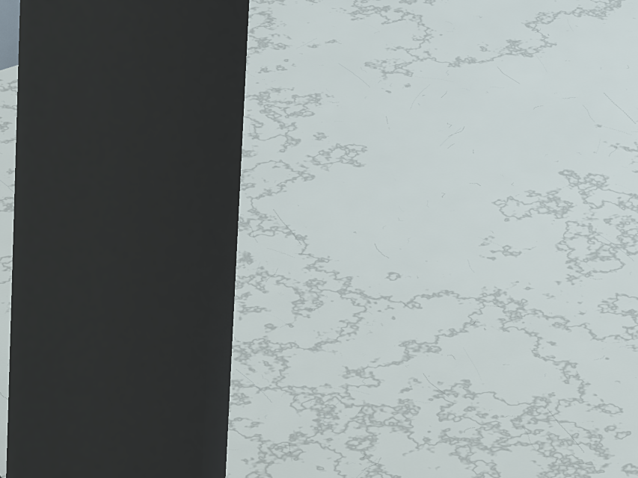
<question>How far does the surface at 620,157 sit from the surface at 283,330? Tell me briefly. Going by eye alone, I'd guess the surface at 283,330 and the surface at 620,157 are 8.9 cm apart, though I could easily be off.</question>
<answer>About 20.9 cm, straight-line.</answer>
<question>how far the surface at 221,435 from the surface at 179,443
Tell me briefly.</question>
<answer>1.7 cm</answer>
